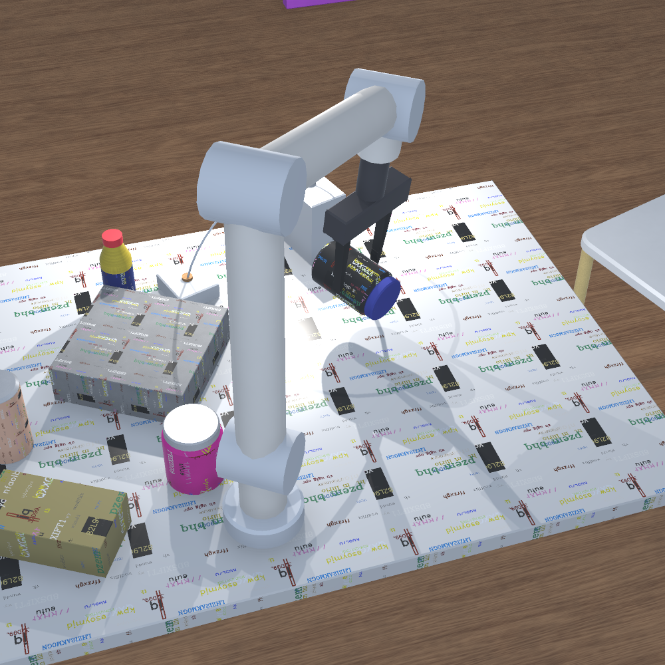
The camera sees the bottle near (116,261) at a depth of 1.69 meters.
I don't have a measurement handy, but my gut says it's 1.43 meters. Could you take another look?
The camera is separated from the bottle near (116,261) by 1.69 meters.
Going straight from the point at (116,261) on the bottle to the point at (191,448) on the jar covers 0.39 meters.
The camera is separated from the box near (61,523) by 1.38 meters.
